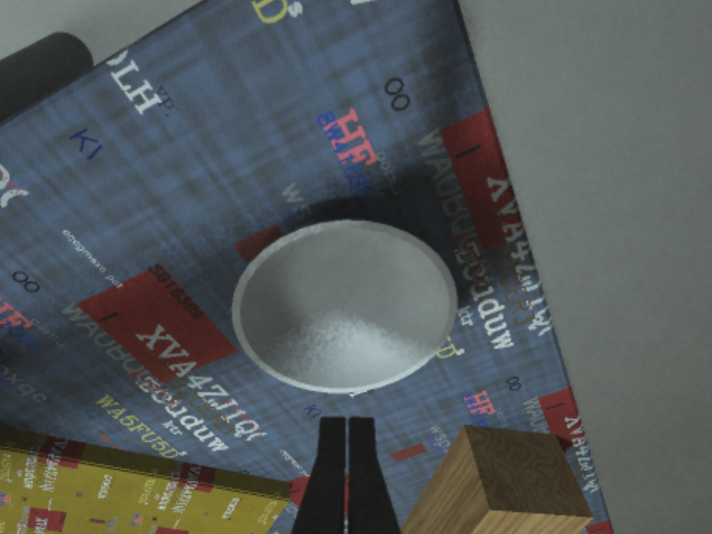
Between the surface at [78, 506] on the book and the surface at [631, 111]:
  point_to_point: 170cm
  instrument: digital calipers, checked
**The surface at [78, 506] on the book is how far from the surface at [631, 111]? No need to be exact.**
170cm

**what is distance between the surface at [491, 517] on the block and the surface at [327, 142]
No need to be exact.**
26cm

